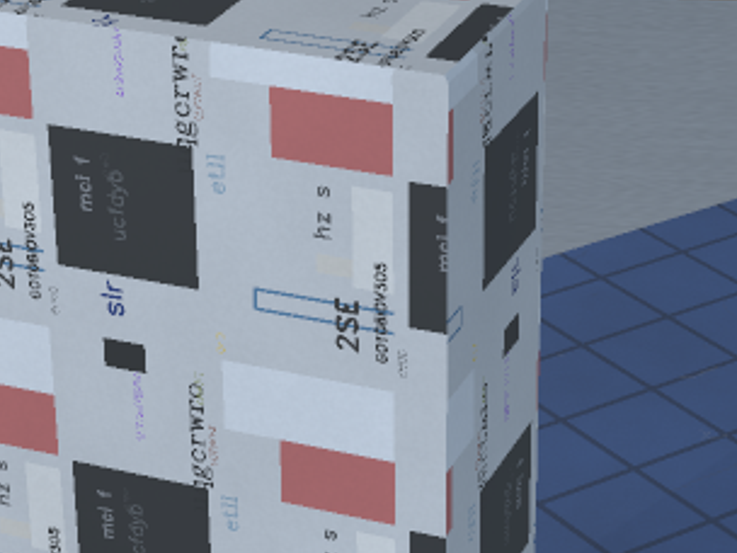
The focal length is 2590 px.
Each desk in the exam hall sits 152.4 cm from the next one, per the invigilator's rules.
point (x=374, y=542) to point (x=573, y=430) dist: 26.5 cm
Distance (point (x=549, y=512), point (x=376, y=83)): 27.2 cm
